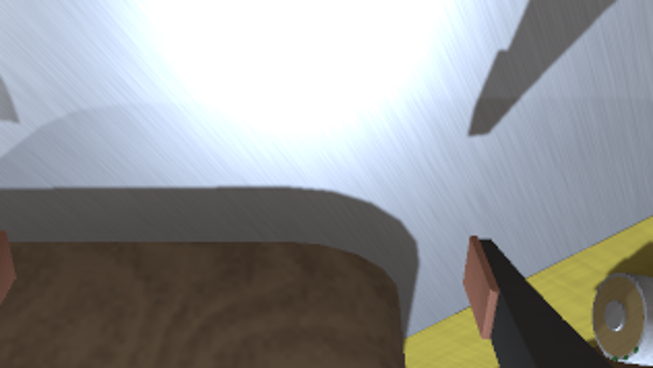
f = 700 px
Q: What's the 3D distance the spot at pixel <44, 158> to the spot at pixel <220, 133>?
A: 4.9 centimetres
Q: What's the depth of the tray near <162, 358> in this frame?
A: 18.9 centimetres
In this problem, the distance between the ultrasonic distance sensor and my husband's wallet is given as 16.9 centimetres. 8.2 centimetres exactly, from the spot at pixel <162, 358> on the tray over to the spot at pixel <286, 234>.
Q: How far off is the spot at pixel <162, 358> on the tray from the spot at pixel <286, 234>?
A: 8.2 centimetres
